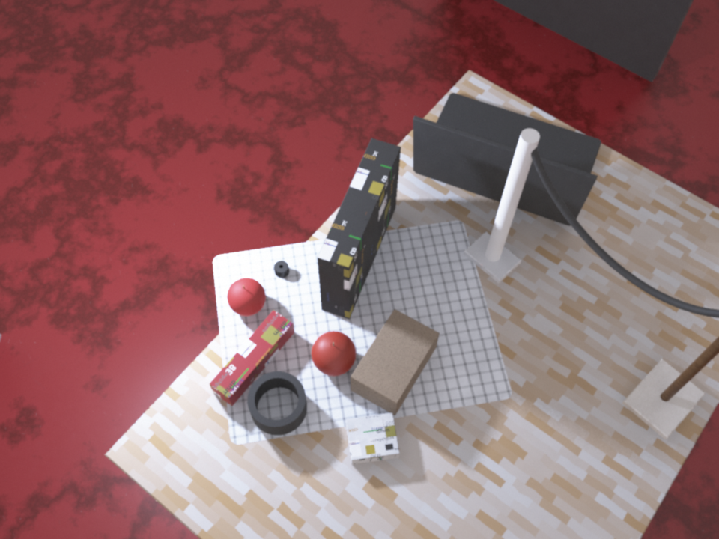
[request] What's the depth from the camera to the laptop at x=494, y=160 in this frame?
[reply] about 144 centimeters
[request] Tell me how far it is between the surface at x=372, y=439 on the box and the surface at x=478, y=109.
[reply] about 78 centimeters
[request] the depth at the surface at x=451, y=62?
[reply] about 261 centimeters
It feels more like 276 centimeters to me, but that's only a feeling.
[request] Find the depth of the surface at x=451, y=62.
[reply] about 261 centimeters
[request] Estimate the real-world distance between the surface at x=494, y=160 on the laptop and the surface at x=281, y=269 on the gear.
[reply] about 45 centimeters
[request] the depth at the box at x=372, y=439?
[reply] about 132 centimeters
